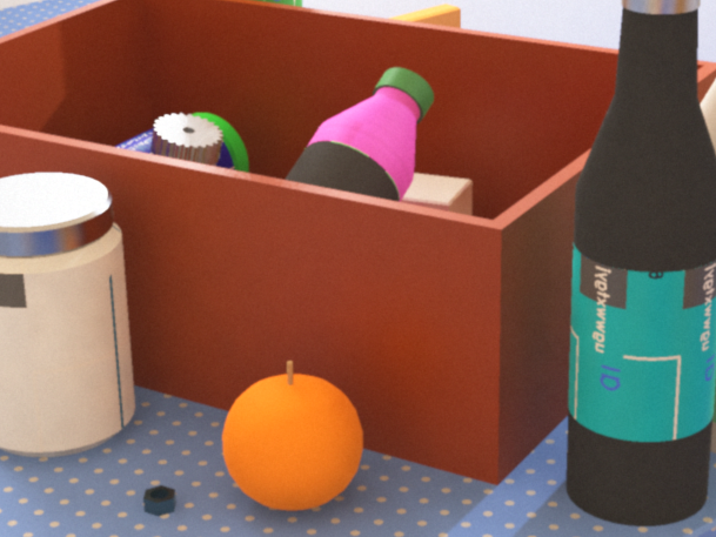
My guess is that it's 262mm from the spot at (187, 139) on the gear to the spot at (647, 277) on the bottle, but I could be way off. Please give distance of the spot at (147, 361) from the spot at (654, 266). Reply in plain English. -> Taking depth into account, the spot at (147, 361) and the spot at (654, 266) are 275mm apart.
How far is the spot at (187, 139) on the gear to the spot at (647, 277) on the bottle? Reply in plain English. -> The distance from the spot at (187, 139) on the gear to the spot at (647, 277) on the bottle is 363mm.
